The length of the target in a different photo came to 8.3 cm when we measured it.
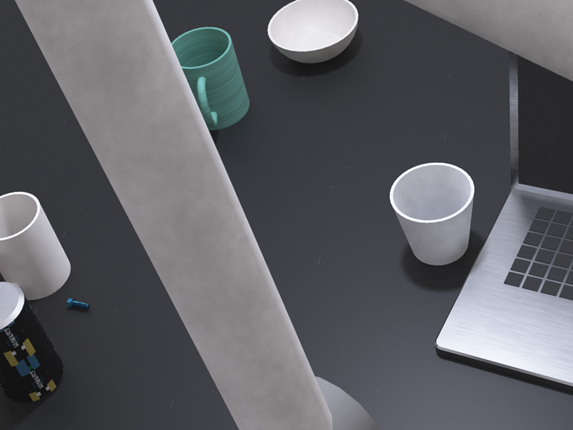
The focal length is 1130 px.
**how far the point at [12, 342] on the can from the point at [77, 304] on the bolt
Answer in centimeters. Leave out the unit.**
15

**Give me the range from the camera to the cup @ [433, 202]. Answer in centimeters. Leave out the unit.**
120

